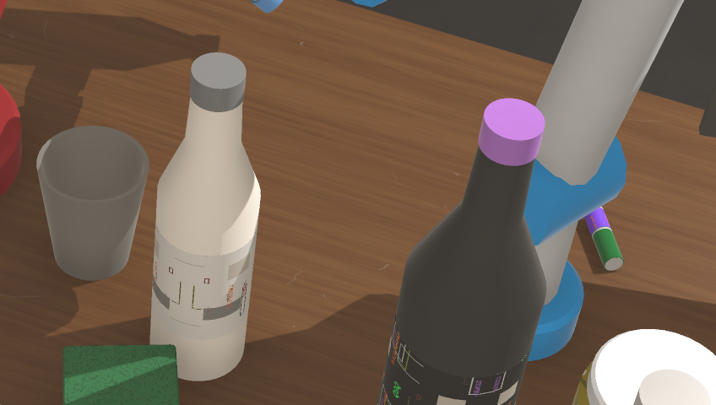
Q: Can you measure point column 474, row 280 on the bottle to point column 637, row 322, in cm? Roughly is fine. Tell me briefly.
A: roughly 31 cm
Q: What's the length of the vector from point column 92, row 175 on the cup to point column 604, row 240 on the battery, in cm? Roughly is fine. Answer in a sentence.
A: The distance is about 35 cm.
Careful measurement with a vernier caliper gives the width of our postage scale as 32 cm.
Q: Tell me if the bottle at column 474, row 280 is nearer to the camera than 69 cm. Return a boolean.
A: False
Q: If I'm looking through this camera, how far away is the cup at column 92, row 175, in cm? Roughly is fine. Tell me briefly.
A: Looks like 115 cm.
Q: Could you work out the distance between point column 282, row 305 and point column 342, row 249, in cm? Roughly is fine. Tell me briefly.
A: Roughly 7 cm.
